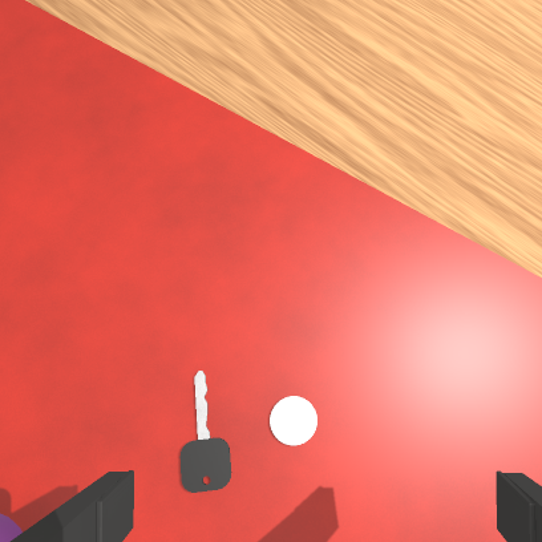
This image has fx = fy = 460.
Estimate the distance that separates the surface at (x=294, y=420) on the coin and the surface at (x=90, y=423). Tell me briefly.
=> Roughly 102 mm.
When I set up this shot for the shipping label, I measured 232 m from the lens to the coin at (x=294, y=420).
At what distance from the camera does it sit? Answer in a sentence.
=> I think there's been a mix-up: it looks like 232 mm, not 232 m.
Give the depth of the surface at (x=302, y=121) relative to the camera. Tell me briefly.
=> The depth is 286 mm.
